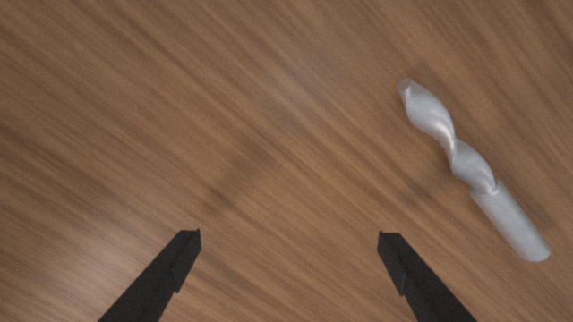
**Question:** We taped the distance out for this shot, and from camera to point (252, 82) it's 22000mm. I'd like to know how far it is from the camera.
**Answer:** It looks closer to 89mm, so I'd double-check that 22000mm.

